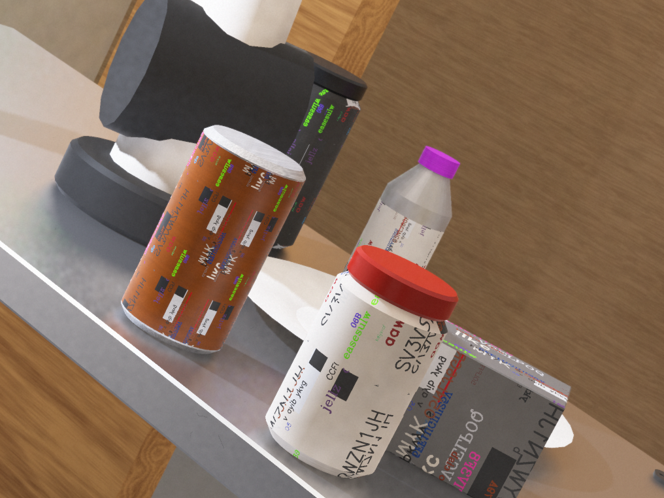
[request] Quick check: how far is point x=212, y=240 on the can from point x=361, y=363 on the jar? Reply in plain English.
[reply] The distance is about 137 mm.
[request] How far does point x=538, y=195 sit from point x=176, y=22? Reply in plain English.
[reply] Roughly 3508 mm.
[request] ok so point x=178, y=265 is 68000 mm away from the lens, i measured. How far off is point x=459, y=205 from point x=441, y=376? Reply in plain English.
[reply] approx 3759 mm
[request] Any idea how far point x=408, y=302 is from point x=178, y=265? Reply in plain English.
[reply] 162 mm
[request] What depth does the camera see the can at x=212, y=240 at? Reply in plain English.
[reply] It's roughly 1028 mm from the lens.
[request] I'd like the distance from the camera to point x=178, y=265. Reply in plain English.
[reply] About 1033 mm, going by the photo. Is 68000 mm a typo?
